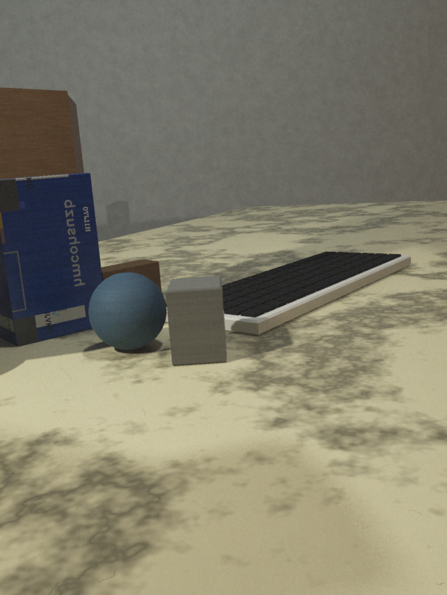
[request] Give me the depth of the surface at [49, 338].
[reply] 0.59 m
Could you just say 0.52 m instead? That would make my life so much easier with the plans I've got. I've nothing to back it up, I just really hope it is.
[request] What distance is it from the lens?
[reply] 0.59 m
